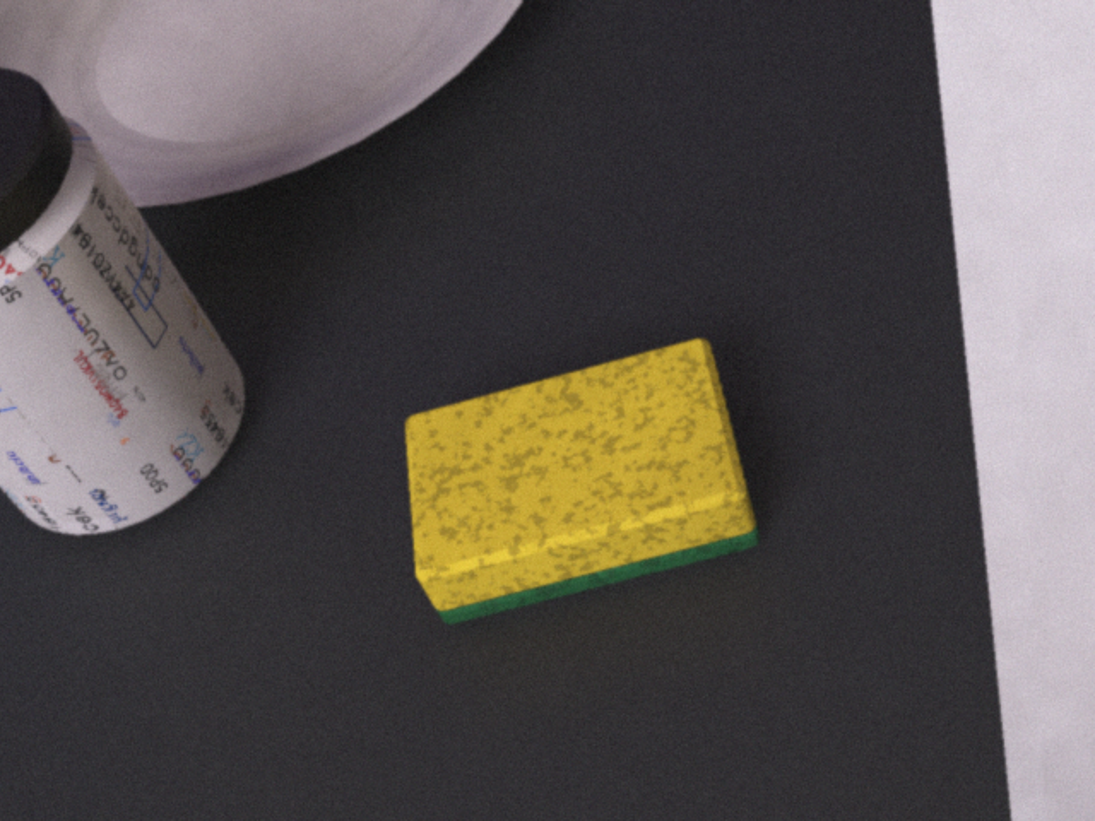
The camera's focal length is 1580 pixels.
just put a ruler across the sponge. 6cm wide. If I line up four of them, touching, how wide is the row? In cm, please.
24cm
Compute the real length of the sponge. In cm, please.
8.8cm
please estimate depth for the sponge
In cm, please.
41.6cm
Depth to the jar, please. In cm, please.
40.8cm
